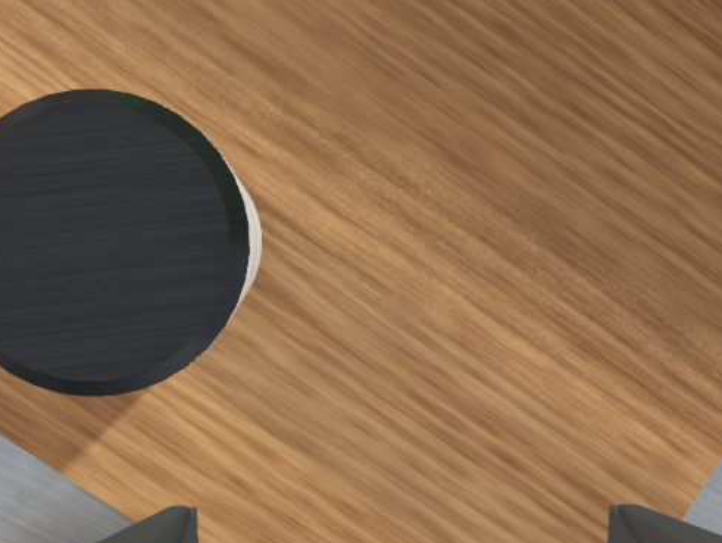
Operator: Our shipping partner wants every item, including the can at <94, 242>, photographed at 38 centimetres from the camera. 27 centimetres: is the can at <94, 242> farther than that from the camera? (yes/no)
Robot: No.
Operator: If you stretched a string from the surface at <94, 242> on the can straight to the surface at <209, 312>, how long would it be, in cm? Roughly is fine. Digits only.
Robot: 3
